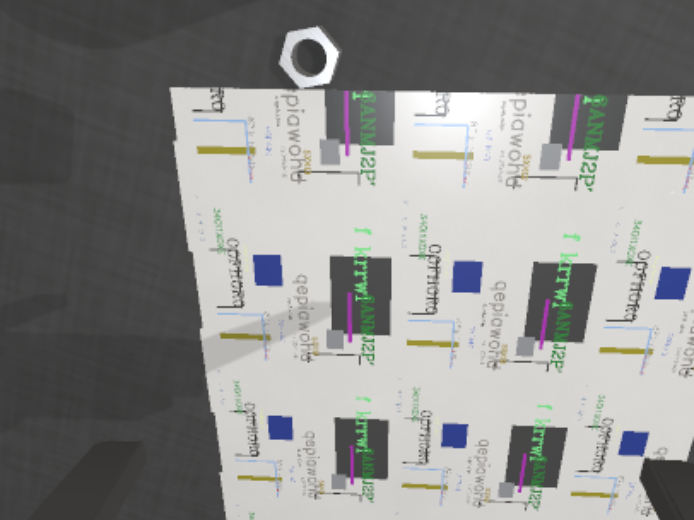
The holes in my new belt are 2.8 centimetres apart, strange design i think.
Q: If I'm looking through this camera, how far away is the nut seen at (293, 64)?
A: roughly 18.2 centimetres
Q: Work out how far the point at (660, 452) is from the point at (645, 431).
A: roughly 1.3 centimetres
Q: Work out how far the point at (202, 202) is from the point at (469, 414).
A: roughly 13.2 centimetres
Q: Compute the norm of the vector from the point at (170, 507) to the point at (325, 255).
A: roughly 14.9 centimetres
